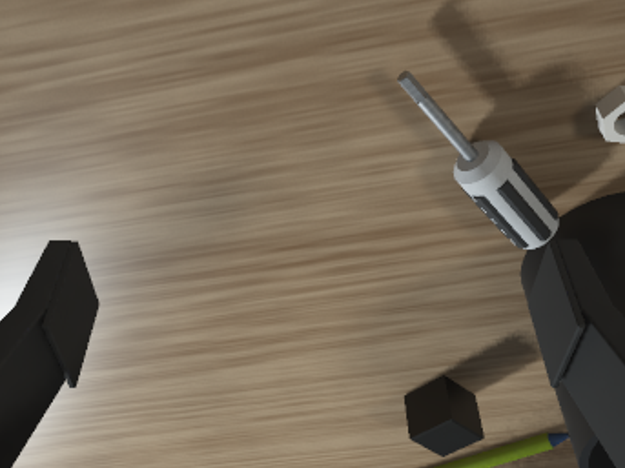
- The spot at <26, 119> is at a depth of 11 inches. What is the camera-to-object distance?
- 11 inches
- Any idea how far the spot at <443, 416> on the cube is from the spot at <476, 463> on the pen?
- 4 inches
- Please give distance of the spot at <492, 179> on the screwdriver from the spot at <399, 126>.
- 1.7 inches
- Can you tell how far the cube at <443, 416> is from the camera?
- 15.5 inches
